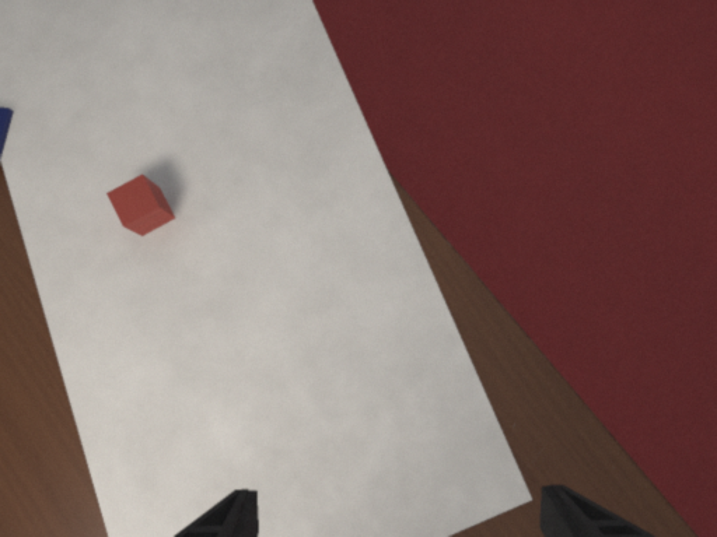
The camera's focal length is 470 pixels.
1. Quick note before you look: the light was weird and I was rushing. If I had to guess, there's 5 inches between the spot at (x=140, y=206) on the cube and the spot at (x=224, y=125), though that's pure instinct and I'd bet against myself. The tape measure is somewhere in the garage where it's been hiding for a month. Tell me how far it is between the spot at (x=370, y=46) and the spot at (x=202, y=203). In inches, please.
47 inches
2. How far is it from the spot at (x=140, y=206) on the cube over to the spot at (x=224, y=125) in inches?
4 inches
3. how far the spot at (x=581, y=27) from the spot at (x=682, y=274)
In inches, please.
30 inches
